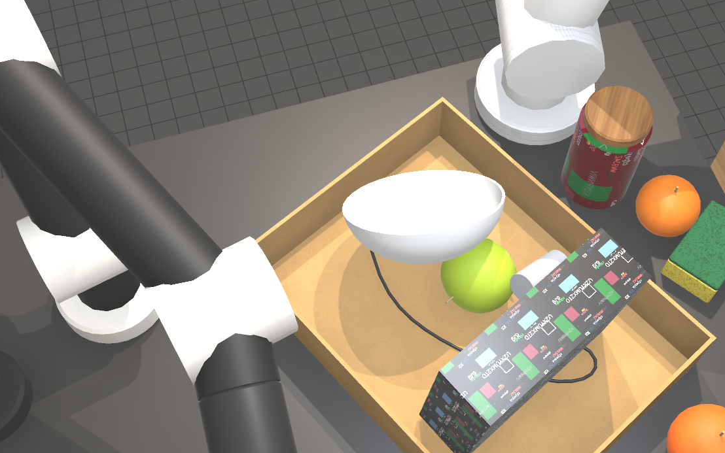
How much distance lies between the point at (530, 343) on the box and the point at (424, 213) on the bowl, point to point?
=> Approximately 25.8 centimetres.
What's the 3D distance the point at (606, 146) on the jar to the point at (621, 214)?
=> Approximately 13.9 centimetres.
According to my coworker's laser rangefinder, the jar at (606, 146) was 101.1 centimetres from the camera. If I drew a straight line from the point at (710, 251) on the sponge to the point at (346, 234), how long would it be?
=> Approximately 38.9 centimetres.
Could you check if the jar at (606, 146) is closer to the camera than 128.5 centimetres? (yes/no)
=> Yes.
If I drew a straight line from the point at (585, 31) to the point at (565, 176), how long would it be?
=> Approximately 17.2 centimetres.
